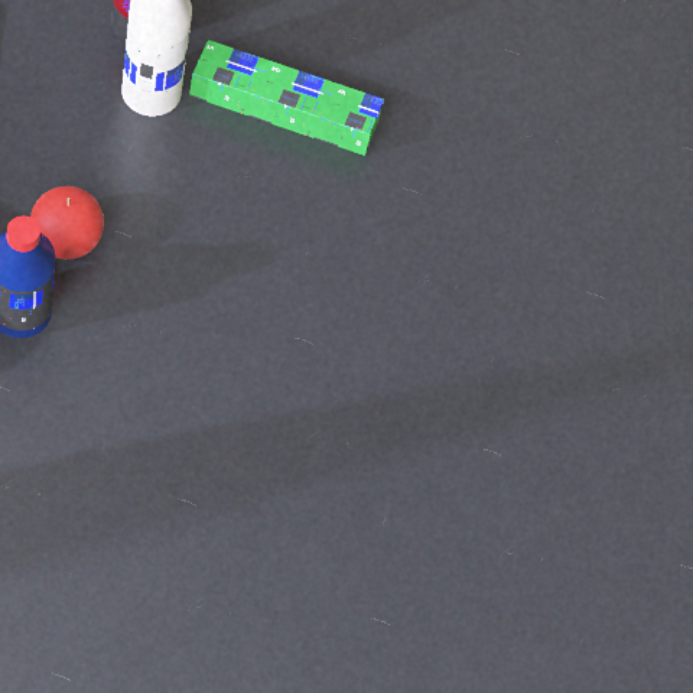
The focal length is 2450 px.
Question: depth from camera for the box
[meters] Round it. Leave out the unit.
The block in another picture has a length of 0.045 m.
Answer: 2.4

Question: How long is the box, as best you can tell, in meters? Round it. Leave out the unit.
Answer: 0.2

